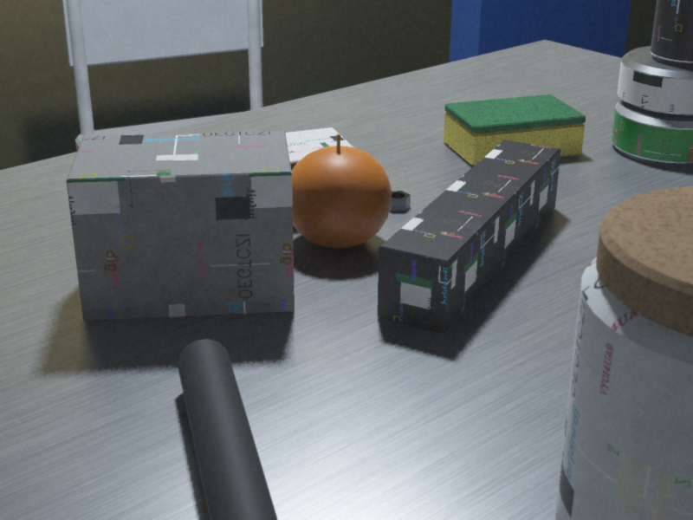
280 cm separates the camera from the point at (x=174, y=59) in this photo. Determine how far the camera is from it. 280 cm.
